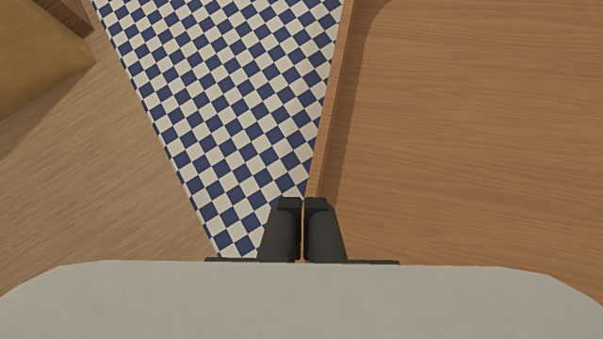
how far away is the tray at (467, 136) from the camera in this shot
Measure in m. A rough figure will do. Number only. 0.22
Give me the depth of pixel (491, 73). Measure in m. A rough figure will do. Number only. 0.22
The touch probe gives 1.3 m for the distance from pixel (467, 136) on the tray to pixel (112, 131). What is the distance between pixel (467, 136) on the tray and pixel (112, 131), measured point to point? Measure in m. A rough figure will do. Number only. 1.3
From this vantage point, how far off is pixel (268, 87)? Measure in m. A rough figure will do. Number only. 0.24
